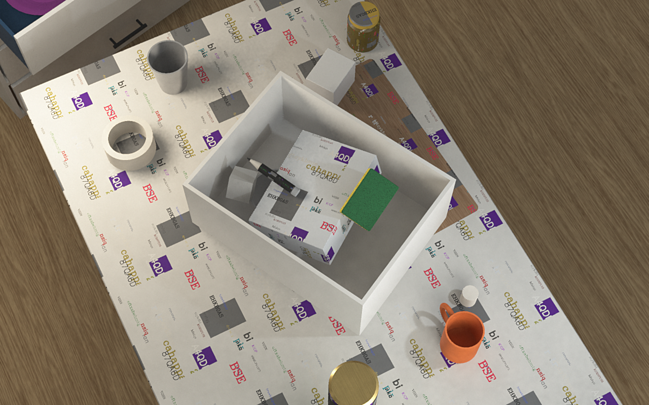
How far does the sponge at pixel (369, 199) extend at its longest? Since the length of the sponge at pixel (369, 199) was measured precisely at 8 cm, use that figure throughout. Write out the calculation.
Real size ≈ 8.0 cm, as given
No estimate is needed, so the answer is 8.0 cm.
